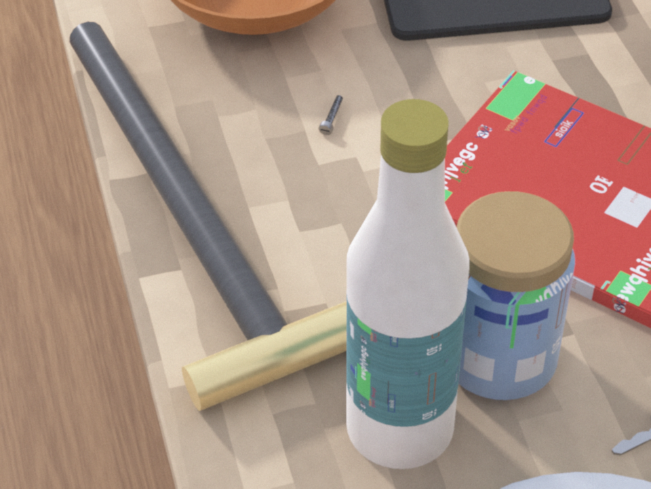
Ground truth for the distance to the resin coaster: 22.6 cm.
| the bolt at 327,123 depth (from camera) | 97.2 cm |
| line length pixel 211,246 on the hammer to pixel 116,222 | 8.1 cm |
